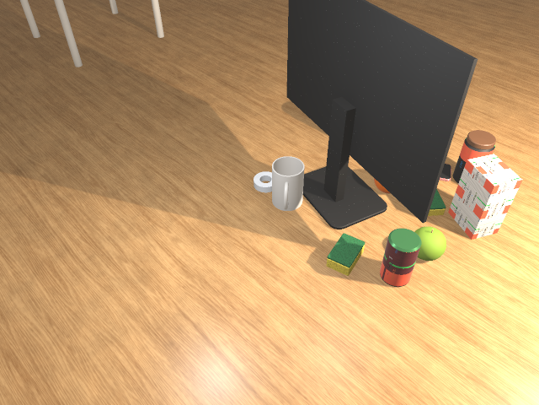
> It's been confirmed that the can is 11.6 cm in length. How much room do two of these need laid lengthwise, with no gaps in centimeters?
23.2 cm
